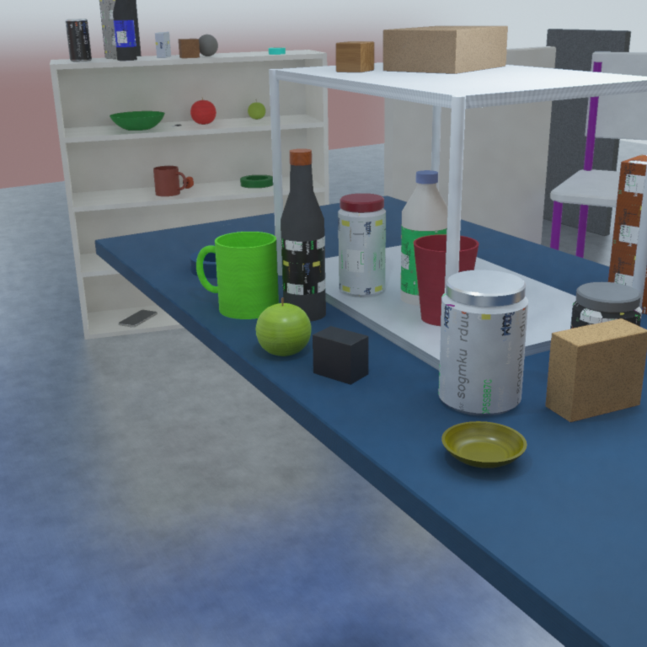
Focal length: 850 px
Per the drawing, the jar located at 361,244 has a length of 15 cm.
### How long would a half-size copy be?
It works out to 7.5 cm.

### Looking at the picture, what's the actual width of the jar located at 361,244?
6.7 cm

